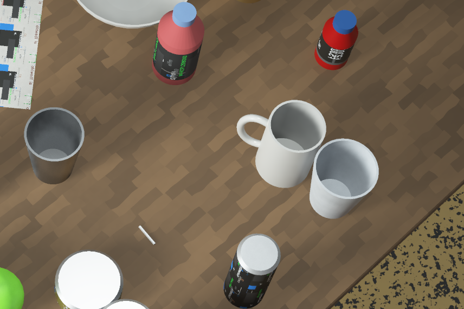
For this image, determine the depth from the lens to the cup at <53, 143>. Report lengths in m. 1.84 meters
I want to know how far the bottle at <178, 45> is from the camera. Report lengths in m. 1.82 meters
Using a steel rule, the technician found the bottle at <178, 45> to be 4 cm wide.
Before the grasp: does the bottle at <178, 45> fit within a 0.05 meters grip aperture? Yep
